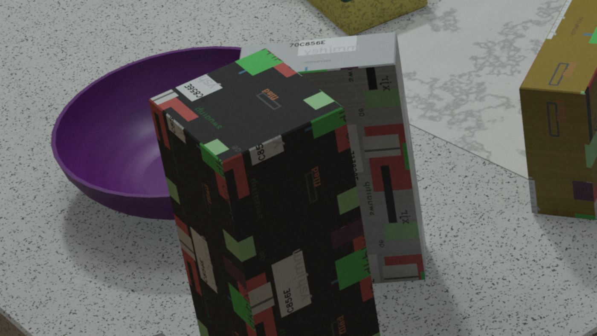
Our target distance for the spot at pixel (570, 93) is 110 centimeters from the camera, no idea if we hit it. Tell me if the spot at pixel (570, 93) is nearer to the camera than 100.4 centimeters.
Nope
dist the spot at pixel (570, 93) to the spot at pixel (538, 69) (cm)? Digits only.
3.3
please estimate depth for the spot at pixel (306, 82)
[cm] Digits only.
107.4
